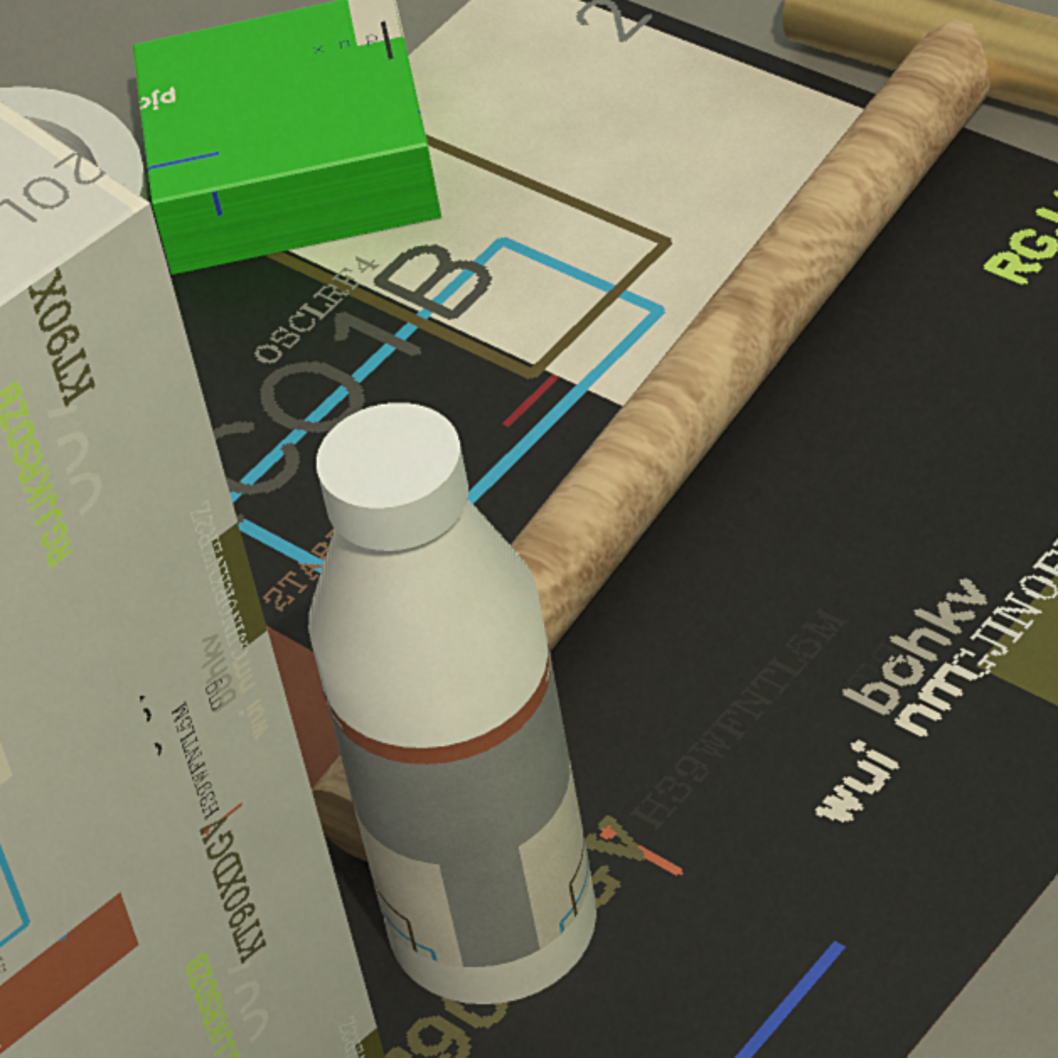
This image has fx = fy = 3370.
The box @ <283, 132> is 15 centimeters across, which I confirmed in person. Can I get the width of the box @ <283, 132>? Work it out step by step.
True size ≈ 15.0 cm, as given
No estimate is needed, so the answer is 15.0 cm.
